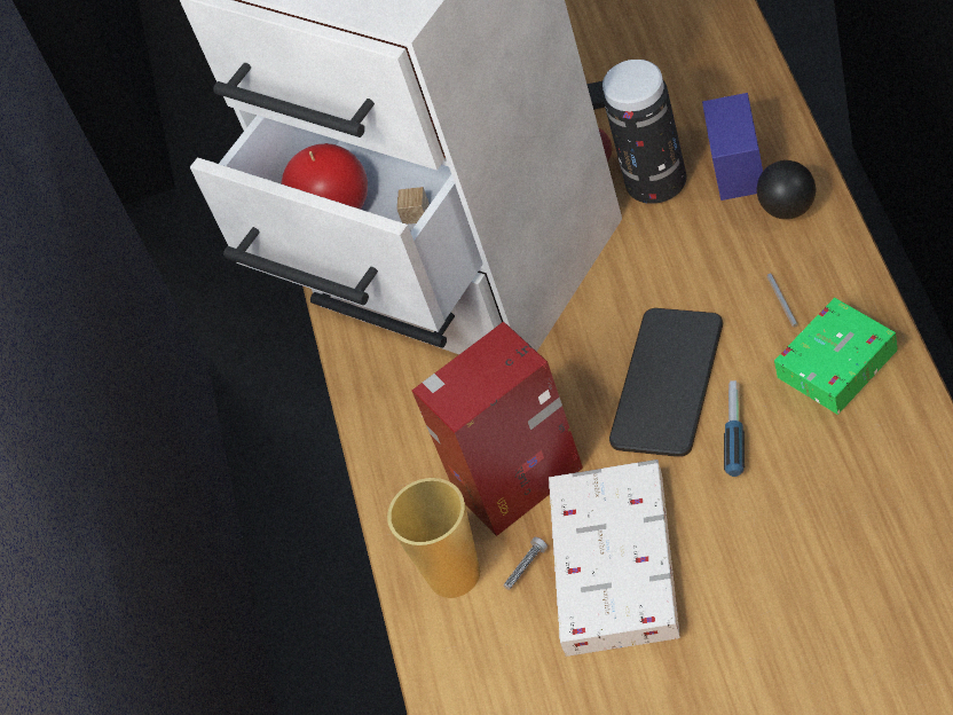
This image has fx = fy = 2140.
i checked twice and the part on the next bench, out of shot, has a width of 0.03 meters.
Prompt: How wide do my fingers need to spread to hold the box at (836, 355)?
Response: 0.09 meters

